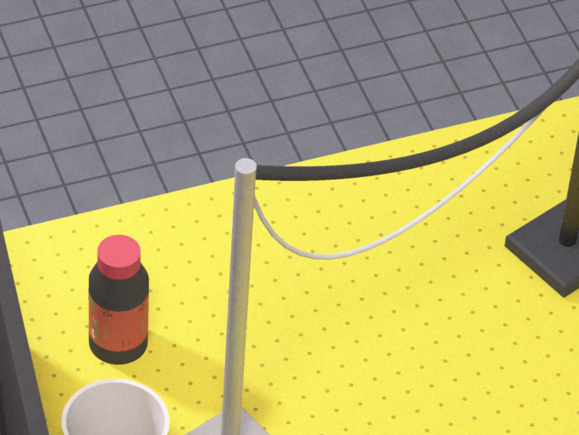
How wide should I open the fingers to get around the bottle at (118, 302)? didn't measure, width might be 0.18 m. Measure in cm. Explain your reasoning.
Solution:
Depth ≈ 195.9 cm
Endpoints: (88, 299), (148, 299)
Size in the image = 148 - 88 = 60 px
Focal length ≈ 2820 px
Physical size = depth × size in the image / focal length = 195.9 × 60 / 2820 = 4.2 cm
